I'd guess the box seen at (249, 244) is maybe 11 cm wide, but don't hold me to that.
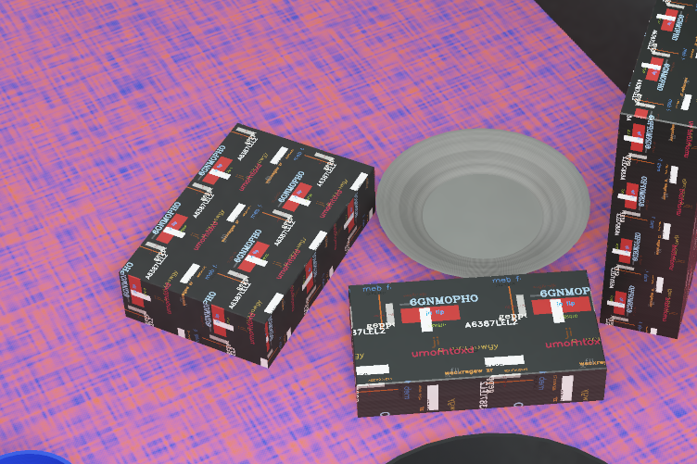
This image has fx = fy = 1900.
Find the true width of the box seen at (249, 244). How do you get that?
Distance ≈ 143.7 cm
Edges: (180, 194), (321, 289)
Apparent span = √((321 − 180)² + (289 − 194)²) = 170 px
True span = distance × apparent span / focal length = 143.7 × 170 / 1900 = 12.9 cm
